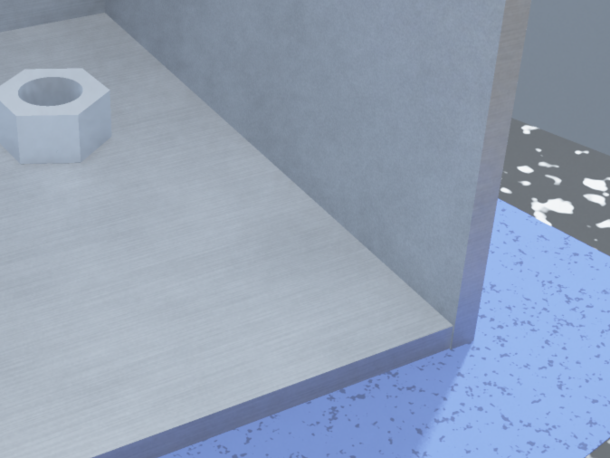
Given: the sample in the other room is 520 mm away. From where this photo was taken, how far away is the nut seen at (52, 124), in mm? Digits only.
331

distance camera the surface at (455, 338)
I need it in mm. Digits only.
287

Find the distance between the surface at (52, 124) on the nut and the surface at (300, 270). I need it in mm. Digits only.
91

